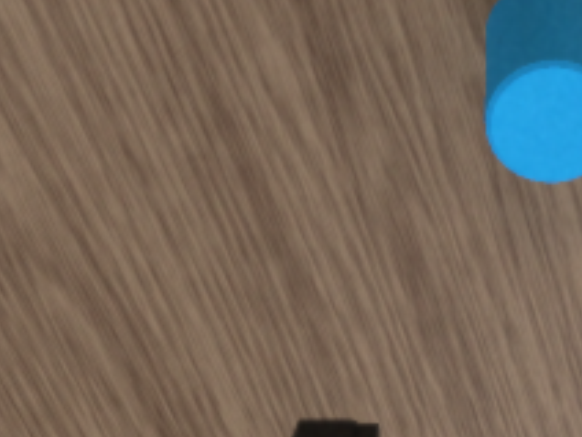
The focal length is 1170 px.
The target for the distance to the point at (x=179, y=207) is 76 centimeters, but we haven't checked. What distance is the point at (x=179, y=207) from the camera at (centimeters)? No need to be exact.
27 centimeters
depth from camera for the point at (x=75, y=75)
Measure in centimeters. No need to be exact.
25 centimeters
